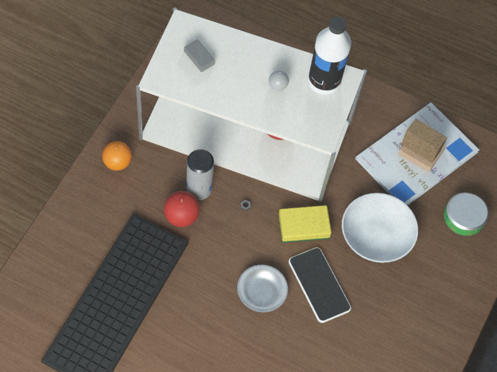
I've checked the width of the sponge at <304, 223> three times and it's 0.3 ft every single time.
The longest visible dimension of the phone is 0.6 ft.
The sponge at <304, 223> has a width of 0.3 ft.
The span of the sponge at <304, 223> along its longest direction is 0.4 ft.
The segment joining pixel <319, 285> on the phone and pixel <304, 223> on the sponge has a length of 0.6 ft.
